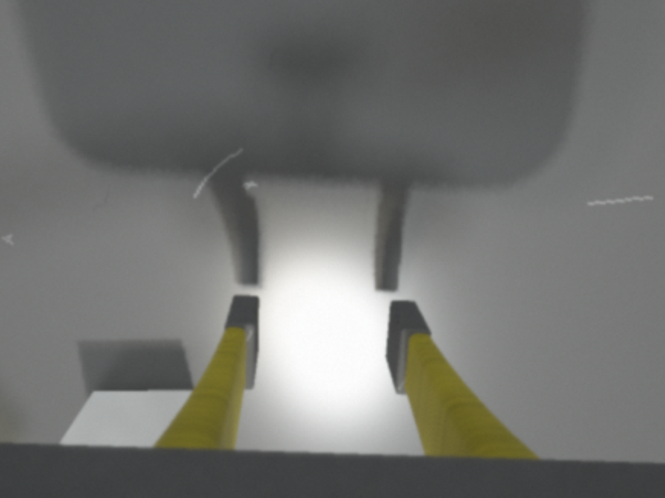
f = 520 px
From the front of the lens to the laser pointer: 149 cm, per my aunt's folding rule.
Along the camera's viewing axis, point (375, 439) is 19.7 cm out.
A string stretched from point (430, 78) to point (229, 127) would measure 6.2 cm.
